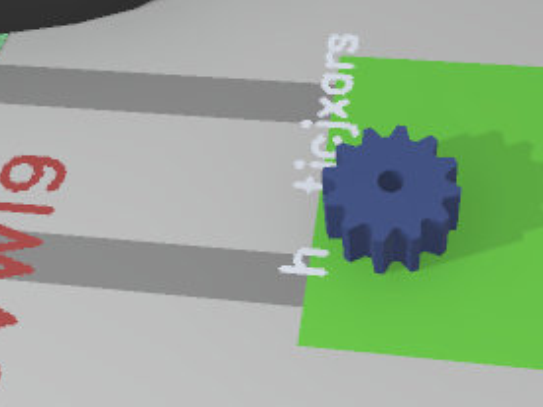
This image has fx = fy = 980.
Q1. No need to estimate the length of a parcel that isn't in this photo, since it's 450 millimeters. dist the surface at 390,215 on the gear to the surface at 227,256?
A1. 39 millimeters.

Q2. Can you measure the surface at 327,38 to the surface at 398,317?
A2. 81 millimeters.

